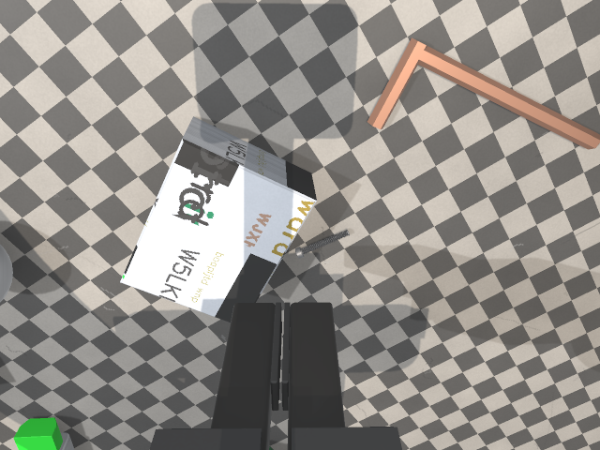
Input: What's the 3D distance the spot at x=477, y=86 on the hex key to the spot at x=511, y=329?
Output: 128 mm
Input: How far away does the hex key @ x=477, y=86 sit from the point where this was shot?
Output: 175 mm
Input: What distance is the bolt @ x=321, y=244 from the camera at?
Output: 207 mm
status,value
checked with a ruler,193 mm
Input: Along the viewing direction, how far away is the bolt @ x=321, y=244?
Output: 193 mm
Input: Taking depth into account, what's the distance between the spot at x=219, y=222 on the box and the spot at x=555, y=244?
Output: 141 mm
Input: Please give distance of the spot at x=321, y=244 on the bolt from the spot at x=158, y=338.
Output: 87 mm
